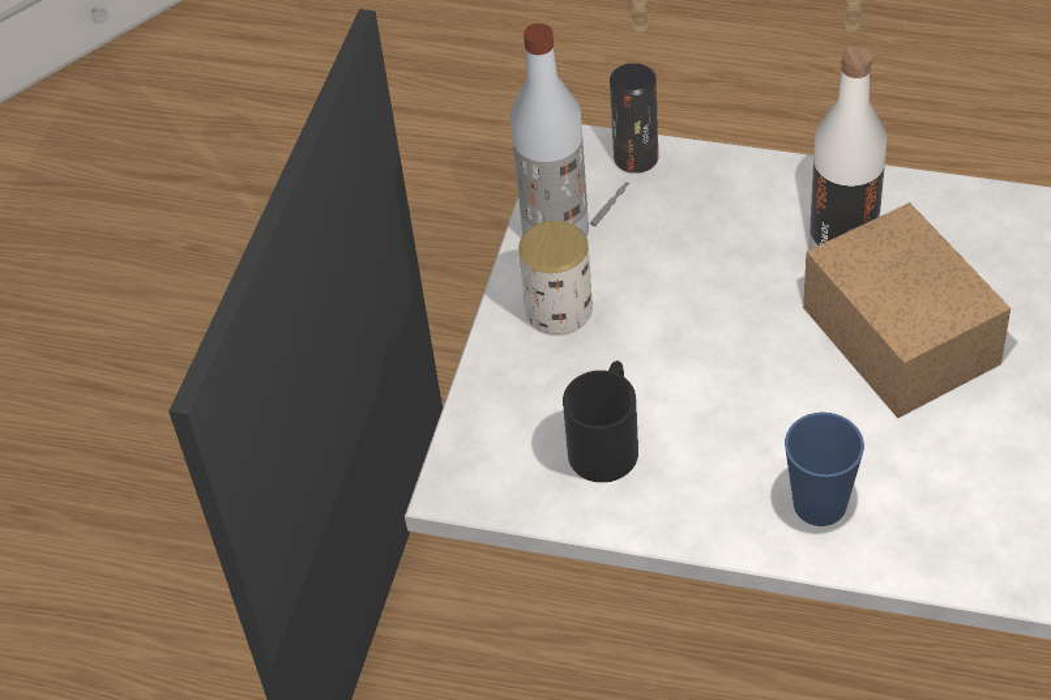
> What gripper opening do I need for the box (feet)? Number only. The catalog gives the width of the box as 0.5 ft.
0.5
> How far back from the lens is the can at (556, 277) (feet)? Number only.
5
